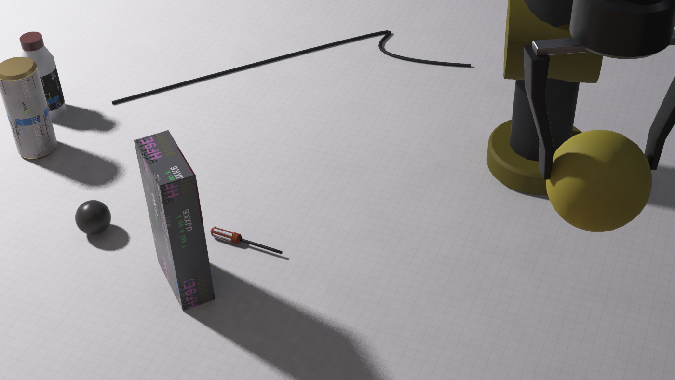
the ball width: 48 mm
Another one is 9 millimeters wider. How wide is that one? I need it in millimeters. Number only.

57

